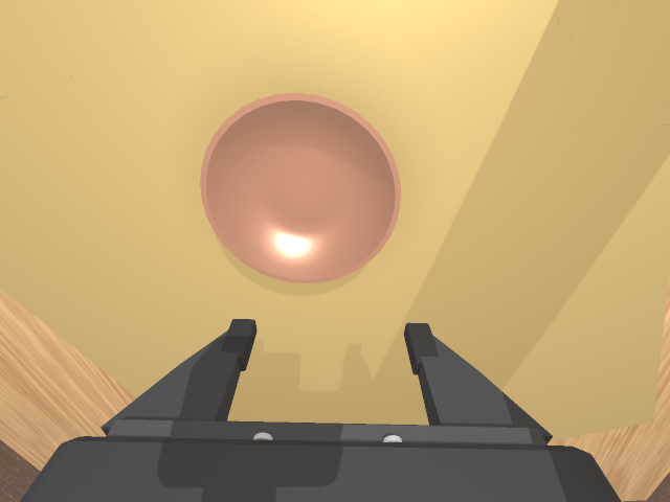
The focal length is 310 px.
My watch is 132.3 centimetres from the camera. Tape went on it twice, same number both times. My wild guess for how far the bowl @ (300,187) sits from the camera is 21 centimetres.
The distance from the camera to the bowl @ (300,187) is 18.5 centimetres.
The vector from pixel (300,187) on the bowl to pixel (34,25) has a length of 14.8 centimetres.
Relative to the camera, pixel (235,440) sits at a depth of 7.9 centimetres.
